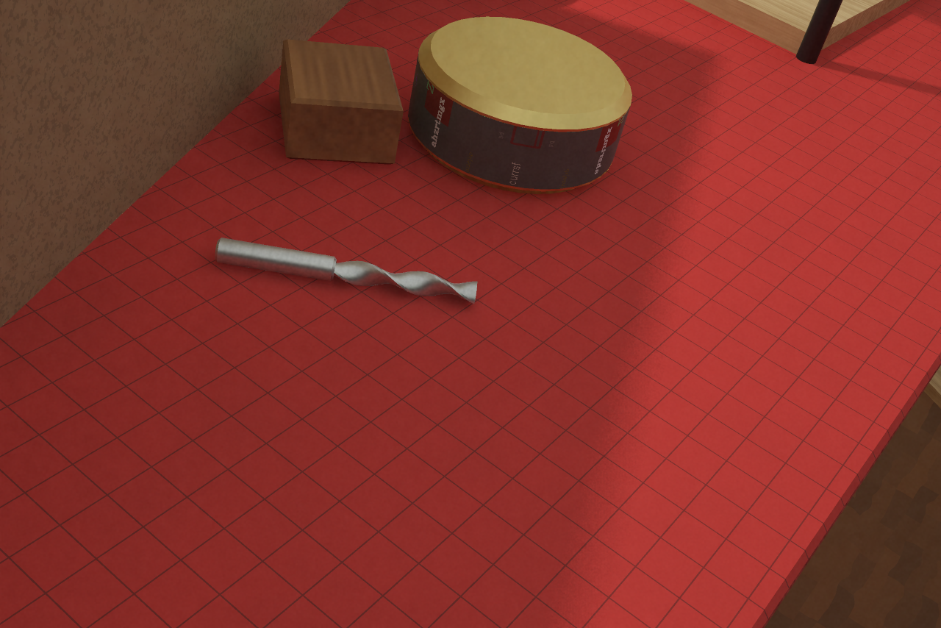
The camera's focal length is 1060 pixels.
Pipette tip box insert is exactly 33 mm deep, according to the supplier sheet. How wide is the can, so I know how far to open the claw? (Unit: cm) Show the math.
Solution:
Distance from the camera ~ 40.2 cm
Opposite edges: (414, 80), (621, 131)
Size in pixels = sqrt((621 - 414)**2 + (131 - 80)**2) = 213 px
Real size = distance from the camera * size in pixels / focal length = 40.2 * 213 / 1060 = 8.1 cm
